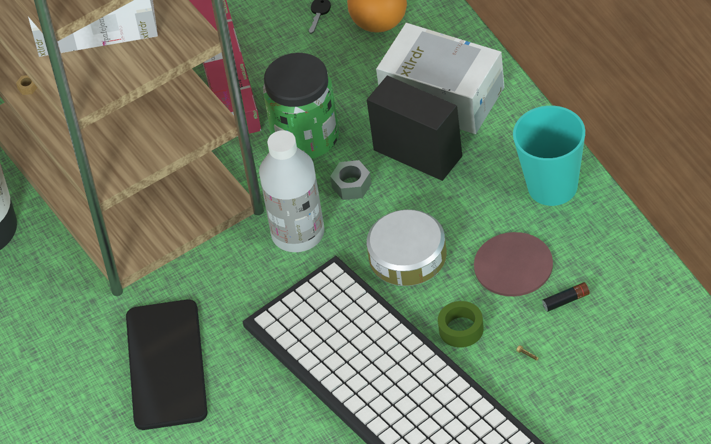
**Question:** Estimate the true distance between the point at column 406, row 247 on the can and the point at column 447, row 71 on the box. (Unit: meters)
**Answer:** 0.23 m.

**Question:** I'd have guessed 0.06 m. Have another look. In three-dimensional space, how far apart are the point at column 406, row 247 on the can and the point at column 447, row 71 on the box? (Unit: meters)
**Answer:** 0.23 m.

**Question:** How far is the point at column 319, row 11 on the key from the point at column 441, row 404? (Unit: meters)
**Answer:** 0.6 m.

